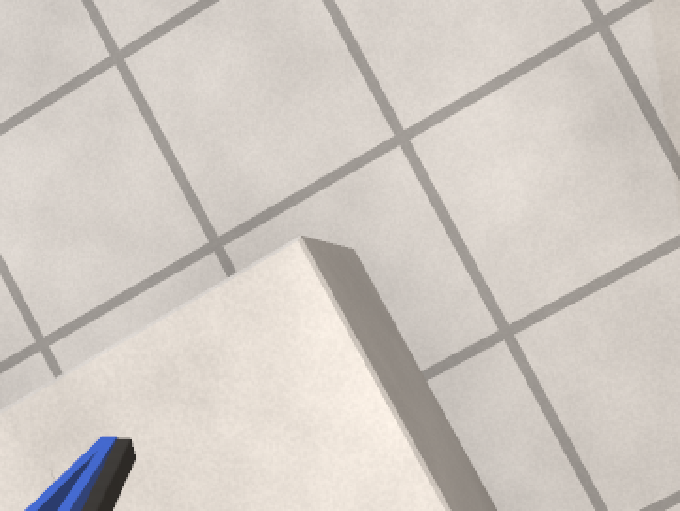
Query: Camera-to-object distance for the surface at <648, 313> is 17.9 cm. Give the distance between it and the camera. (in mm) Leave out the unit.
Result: 179
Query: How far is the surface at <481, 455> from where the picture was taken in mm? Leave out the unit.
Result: 186
